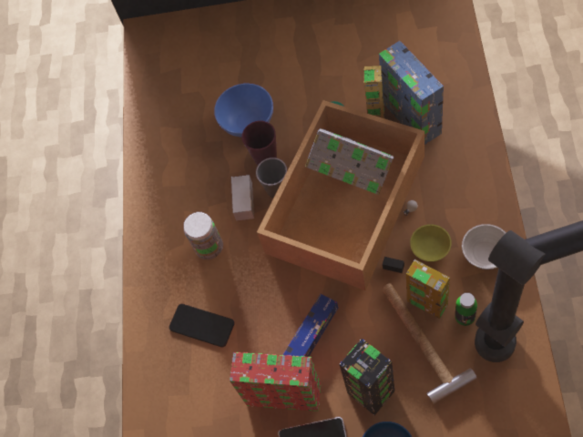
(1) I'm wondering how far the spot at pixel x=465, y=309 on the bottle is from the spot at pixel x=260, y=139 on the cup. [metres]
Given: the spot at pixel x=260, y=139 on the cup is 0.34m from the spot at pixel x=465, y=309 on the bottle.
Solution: 0.34m
